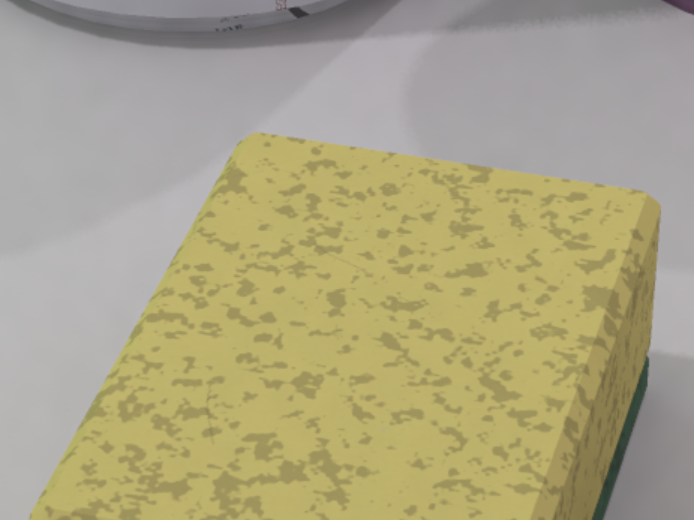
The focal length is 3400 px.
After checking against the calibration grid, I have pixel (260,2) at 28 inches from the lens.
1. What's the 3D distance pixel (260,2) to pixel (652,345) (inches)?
5.2 inches
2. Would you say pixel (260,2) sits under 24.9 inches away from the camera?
no
